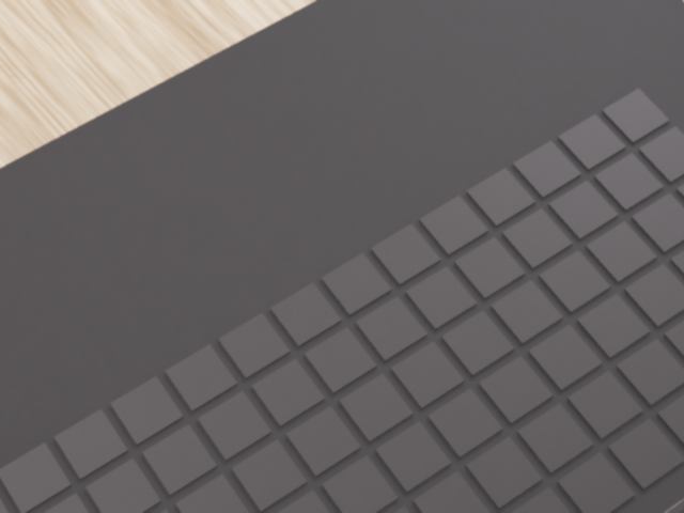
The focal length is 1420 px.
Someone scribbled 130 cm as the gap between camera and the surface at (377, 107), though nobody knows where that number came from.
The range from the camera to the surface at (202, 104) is 48.2 cm.
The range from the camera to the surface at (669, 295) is 44.3 cm.
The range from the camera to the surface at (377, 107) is 48.1 cm.
